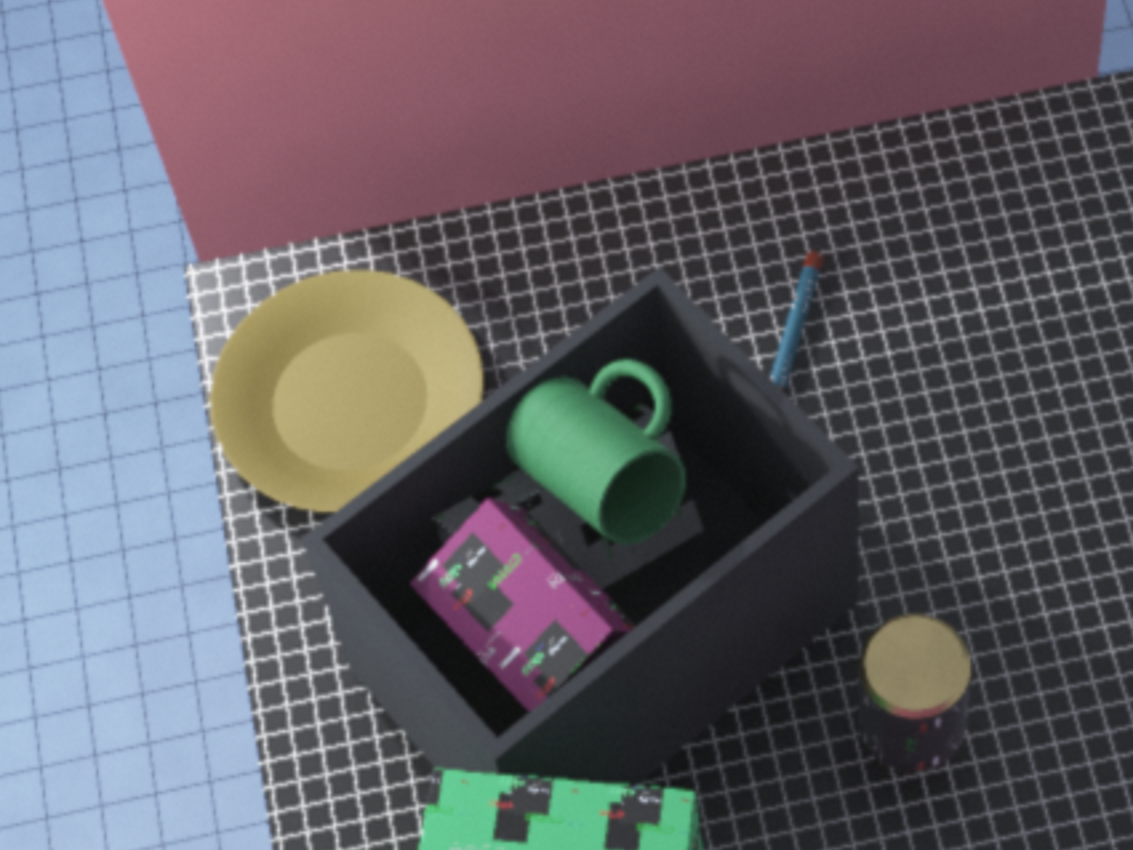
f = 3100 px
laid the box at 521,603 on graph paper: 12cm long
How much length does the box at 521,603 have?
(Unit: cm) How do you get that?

Physical size = 12.0 cm (as stated)
Answer: 12.0 cm
